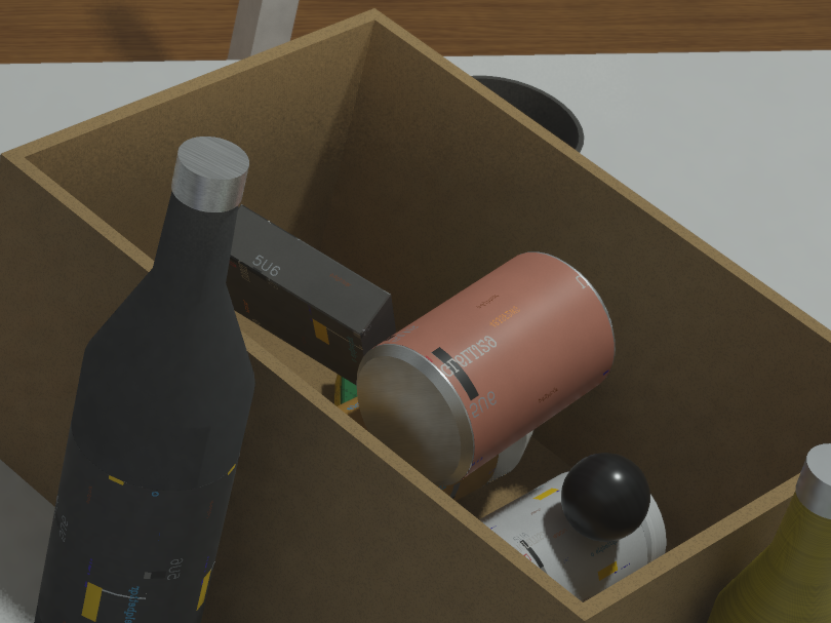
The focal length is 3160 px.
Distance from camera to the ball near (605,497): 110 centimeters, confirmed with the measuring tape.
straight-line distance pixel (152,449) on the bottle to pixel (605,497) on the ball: 19 centimeters
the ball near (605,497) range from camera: 110 centimeters
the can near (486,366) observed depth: 107 centimeters
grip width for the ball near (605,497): 3 centimeters
